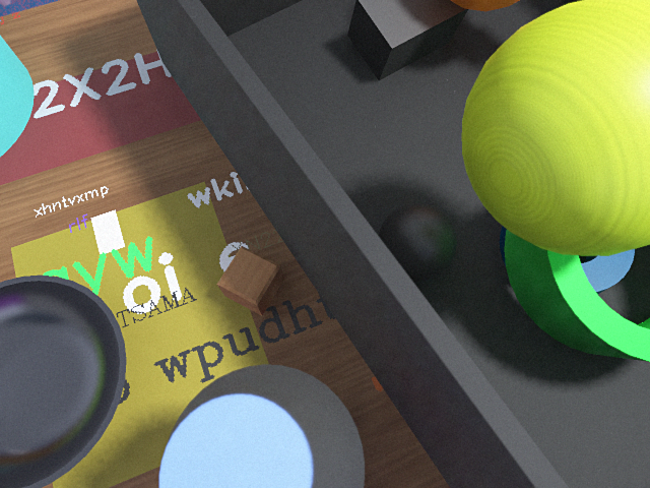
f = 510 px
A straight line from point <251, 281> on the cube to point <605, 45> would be 18 cm long.
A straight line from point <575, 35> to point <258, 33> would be 24 cm long.
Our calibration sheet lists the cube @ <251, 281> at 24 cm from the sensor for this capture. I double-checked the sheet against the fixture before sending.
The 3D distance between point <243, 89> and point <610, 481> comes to 22 cm.
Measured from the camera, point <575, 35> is 14 cm away.
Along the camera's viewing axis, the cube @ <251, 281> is 24 cm out.
